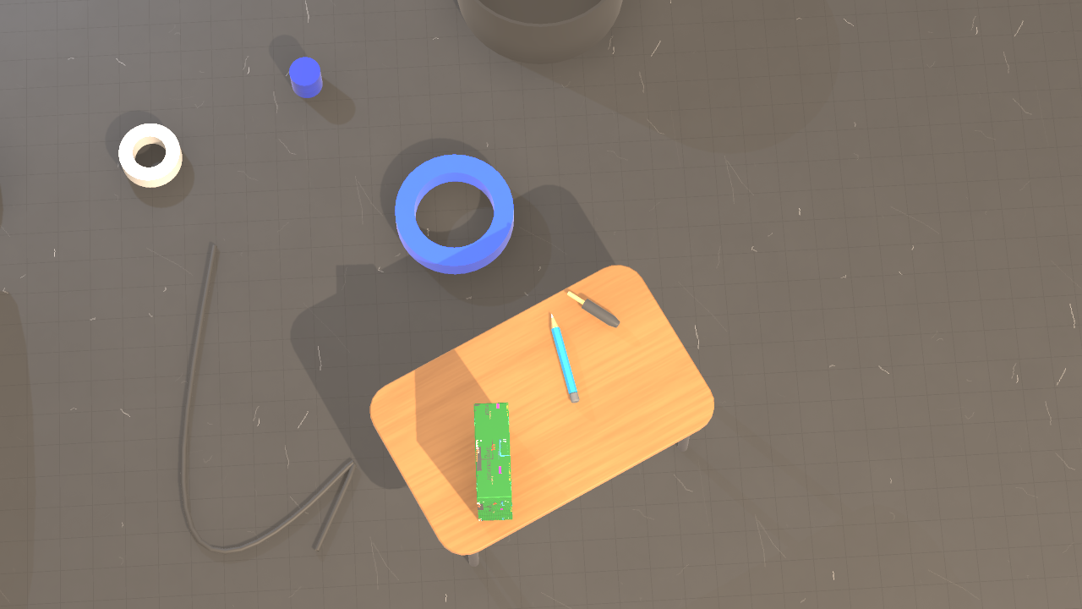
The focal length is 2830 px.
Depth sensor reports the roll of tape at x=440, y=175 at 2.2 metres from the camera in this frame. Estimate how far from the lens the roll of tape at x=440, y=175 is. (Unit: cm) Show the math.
Depth = 220.0 cm (given)
Answer: 220.0 cm
